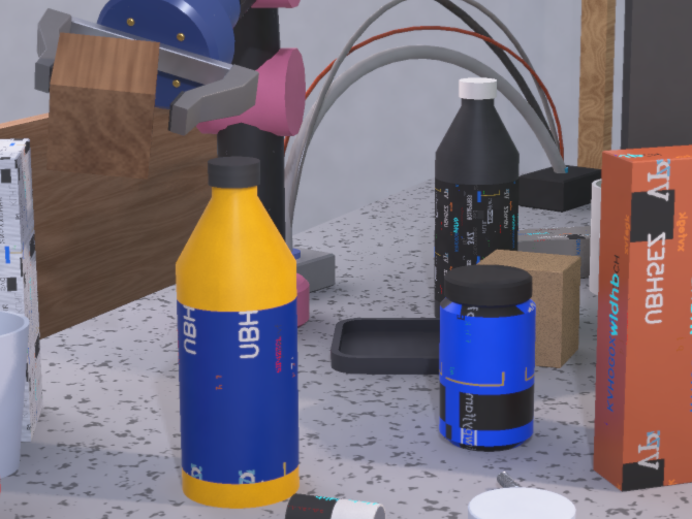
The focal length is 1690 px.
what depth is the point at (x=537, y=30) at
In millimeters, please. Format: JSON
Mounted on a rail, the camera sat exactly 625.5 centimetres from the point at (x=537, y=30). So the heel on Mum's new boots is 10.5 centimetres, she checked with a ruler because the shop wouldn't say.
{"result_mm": 6255}
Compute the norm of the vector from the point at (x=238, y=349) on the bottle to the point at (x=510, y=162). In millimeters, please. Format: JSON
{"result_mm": 543}
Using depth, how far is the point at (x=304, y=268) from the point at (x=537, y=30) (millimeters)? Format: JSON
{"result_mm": 4605}
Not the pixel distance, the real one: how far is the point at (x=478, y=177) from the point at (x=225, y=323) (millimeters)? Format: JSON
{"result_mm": 519}
